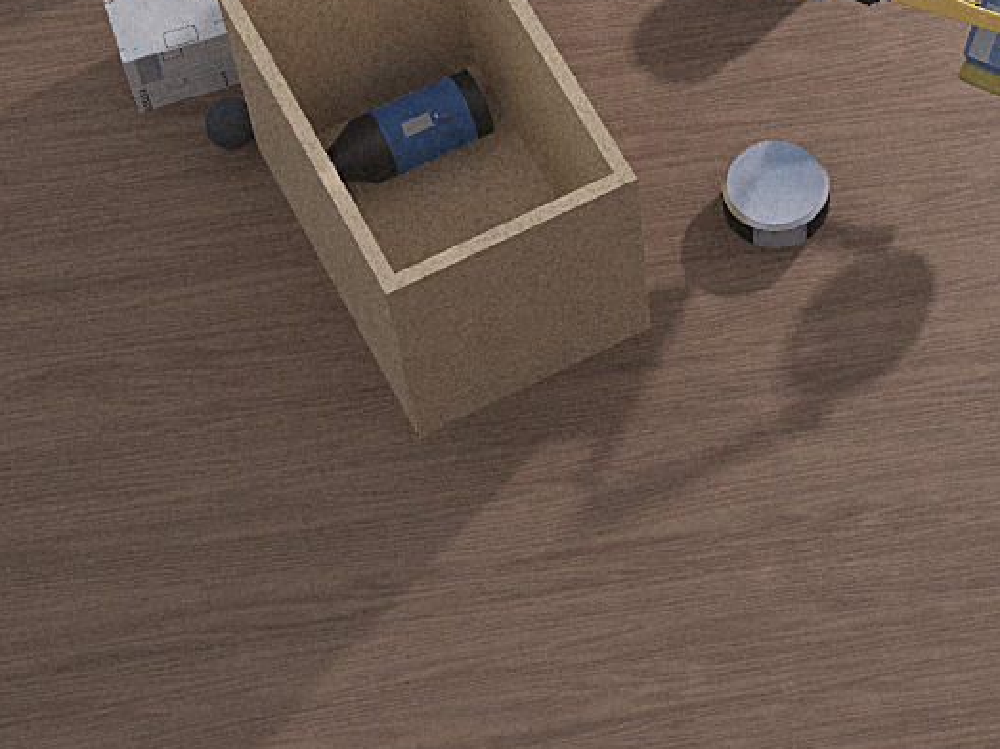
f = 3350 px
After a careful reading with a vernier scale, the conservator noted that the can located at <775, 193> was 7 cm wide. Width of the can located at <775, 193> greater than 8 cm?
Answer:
no
